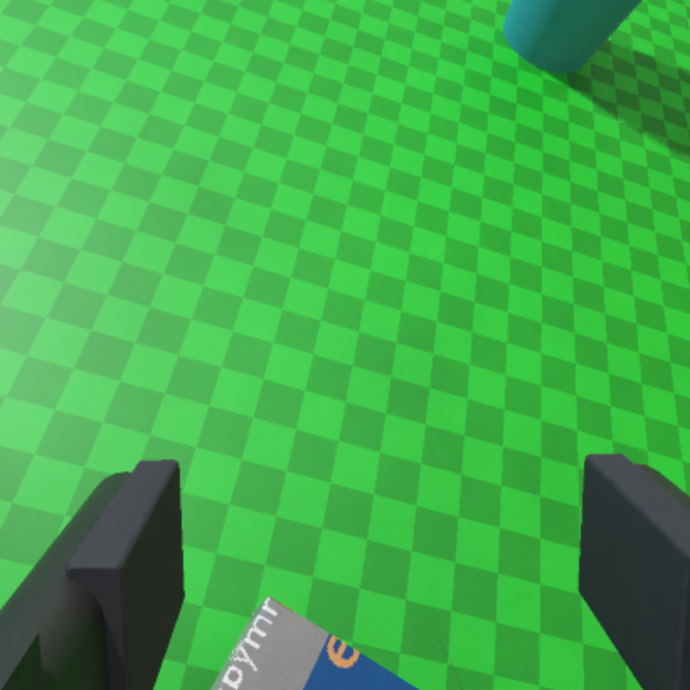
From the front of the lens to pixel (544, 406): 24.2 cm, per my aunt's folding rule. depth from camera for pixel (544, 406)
Depth: 24.2 cm.
